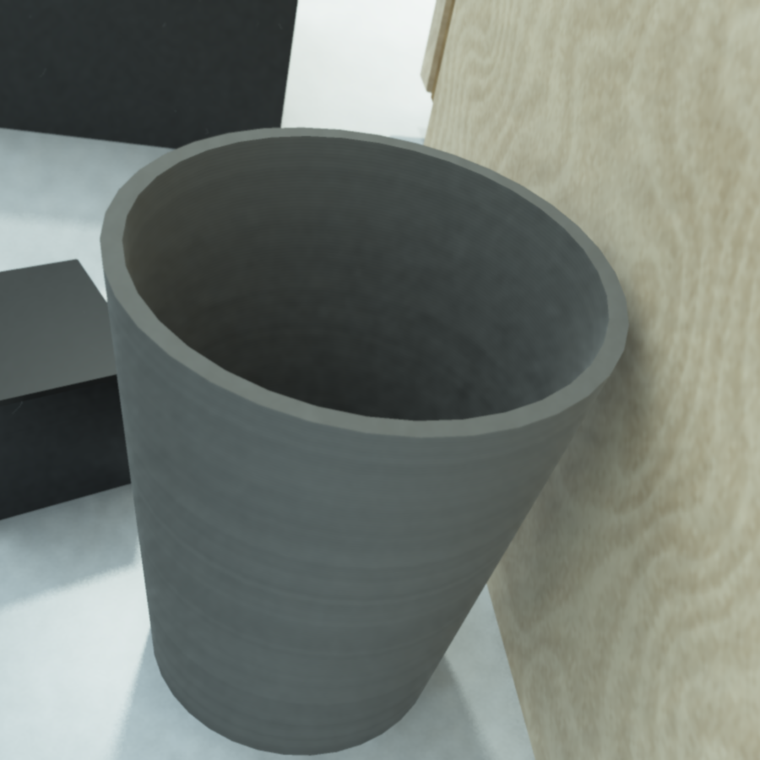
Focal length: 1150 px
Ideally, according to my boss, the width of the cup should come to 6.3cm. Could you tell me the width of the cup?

It's about 6.9cm across.

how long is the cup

9.9cm, roughly.

